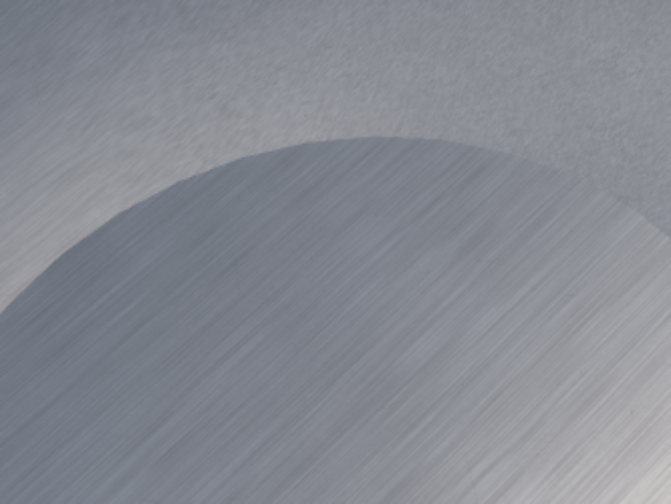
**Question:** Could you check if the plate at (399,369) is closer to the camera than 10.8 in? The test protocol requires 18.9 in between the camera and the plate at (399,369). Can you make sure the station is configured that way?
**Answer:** Yes

